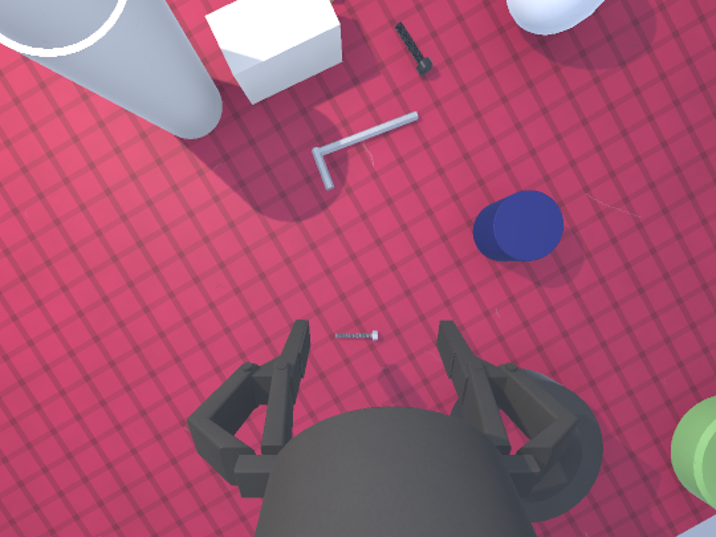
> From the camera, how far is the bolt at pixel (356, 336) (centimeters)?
23.8cm
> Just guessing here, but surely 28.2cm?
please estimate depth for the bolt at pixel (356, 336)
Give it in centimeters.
23.8cm
